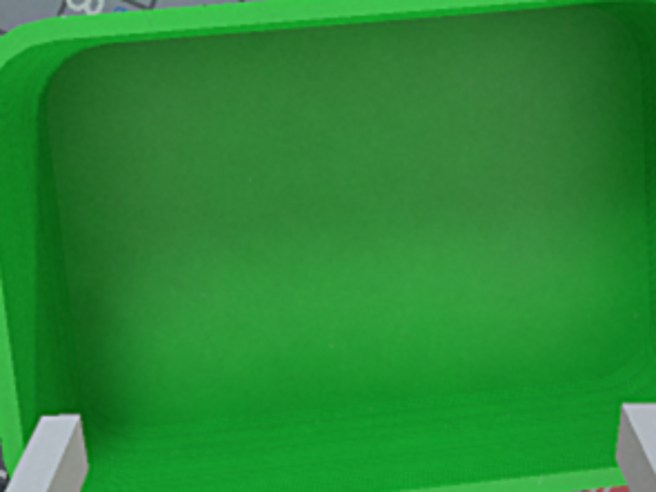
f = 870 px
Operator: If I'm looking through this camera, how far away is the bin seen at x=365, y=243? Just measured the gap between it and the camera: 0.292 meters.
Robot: 0.292 meters
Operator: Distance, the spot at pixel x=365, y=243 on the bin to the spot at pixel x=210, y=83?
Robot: Roughly 0.073 meters
